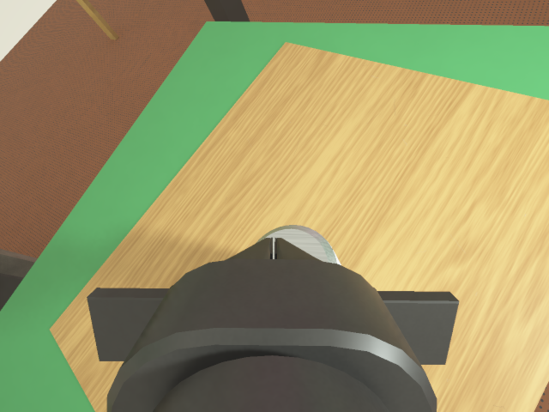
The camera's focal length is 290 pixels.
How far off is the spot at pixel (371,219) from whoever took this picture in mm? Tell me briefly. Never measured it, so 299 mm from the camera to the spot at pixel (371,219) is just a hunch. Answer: Around 289 mm.
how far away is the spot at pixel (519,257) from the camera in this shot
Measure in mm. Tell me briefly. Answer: 237 mm, roughly.
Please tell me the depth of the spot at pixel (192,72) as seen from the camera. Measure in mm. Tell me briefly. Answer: Somewhere near 496 mm.
